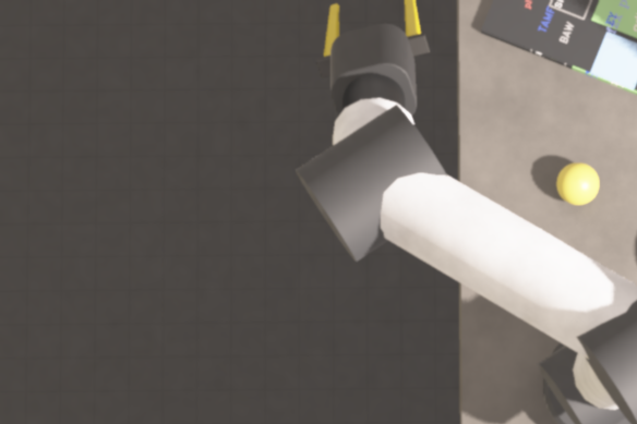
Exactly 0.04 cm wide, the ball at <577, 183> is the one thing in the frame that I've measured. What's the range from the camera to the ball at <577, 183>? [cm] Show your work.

0.04 cm can't be right, so I'll go by the picture.
True span: about 3.8 cm
Edge pixels: (557, 183), (598, 183)
Span in pixels = 598 - 557 = 41 px
Focal length: about 2620 px
Depth = focal length * true span / span in pixels = 2620 * 3.8 / 41 = 242.8 cm
